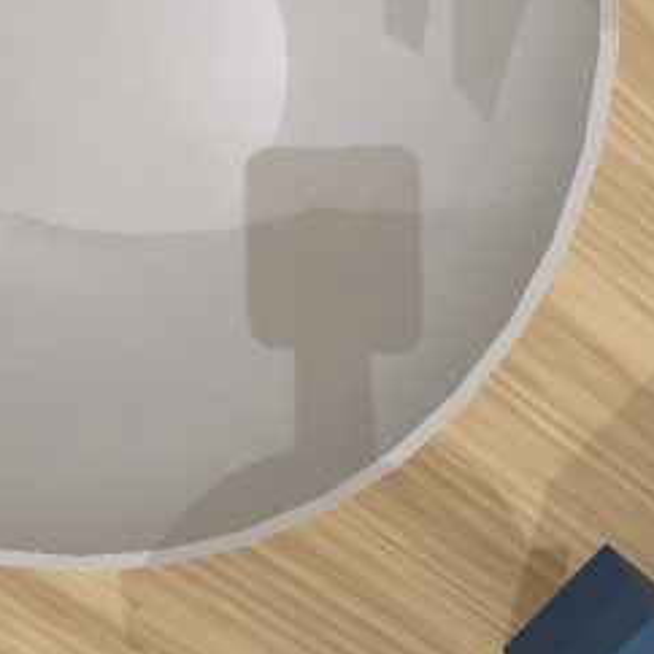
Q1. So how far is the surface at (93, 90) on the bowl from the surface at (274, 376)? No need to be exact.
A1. It's about 0.07 m.

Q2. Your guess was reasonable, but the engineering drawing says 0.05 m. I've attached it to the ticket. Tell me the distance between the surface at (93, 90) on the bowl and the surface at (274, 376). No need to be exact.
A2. No need to estimate: it's 0.05 m.

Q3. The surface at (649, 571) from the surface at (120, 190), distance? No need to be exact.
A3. Straight line: 0.11 m.

